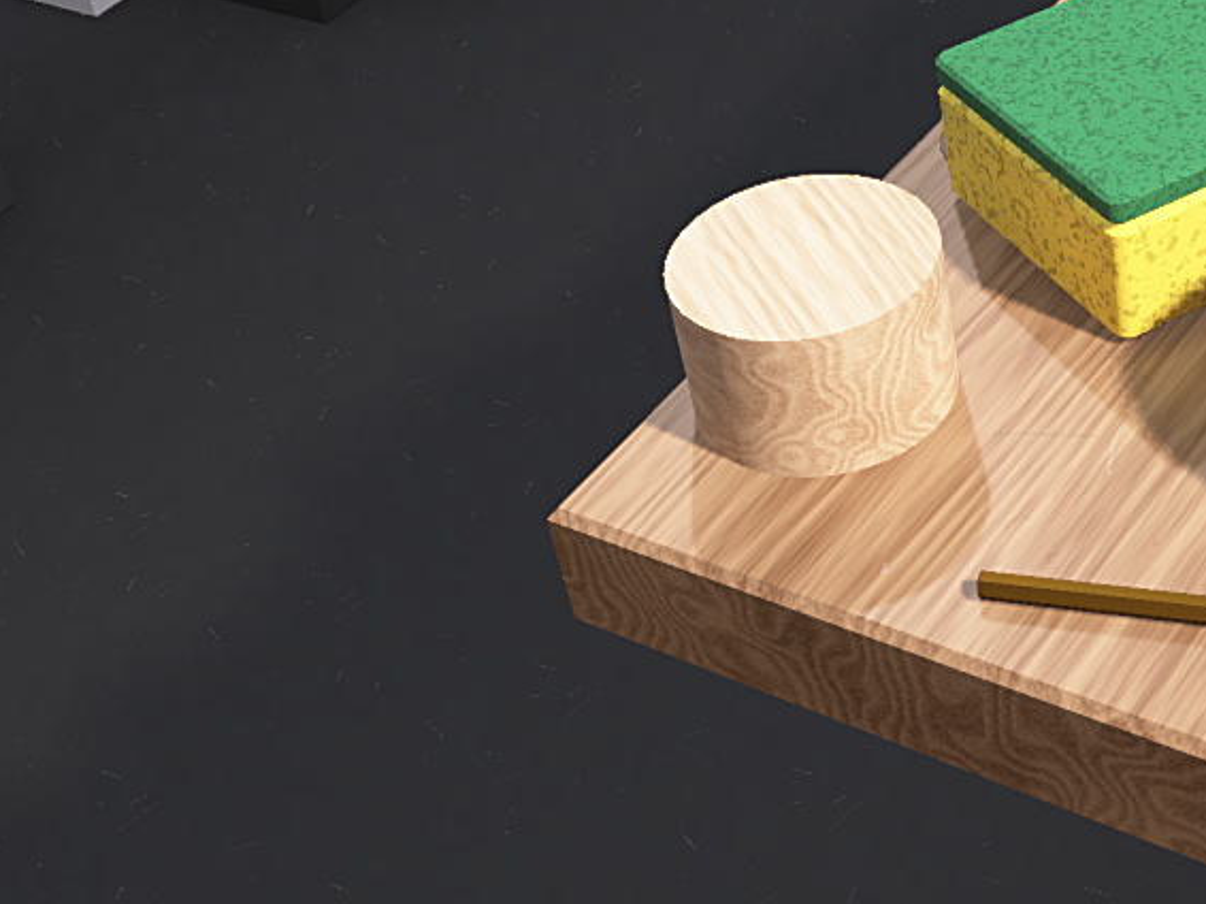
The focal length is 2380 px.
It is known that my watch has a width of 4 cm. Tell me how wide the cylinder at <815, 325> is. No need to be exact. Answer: 5 cm
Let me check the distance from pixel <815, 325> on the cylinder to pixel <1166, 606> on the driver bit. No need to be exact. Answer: 8 cm
